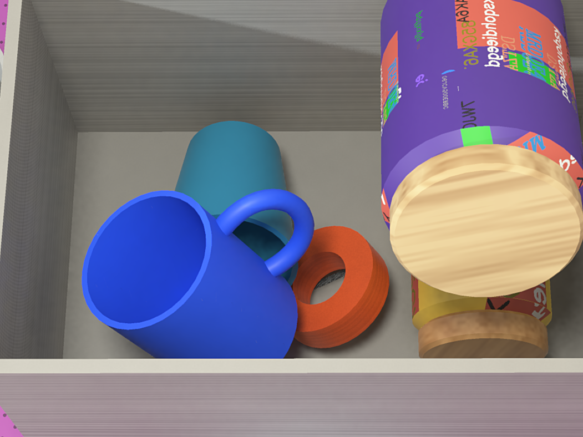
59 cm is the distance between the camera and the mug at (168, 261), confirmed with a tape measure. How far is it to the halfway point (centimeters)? 29.5 cm
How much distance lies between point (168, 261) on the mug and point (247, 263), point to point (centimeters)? 4.7 cm
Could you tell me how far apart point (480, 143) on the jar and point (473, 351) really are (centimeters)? 14.2 cm
